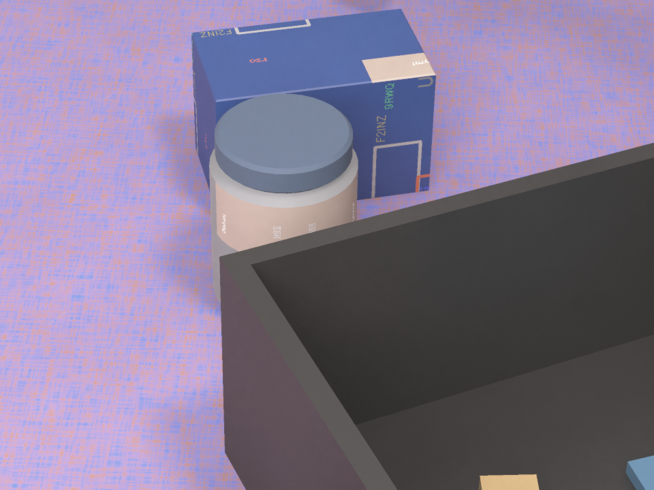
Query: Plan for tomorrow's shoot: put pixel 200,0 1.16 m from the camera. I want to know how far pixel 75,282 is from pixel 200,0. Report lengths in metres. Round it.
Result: 0.3 m
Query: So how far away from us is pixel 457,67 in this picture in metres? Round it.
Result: 1.14 m
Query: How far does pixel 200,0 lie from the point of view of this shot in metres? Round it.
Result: 1.2 m
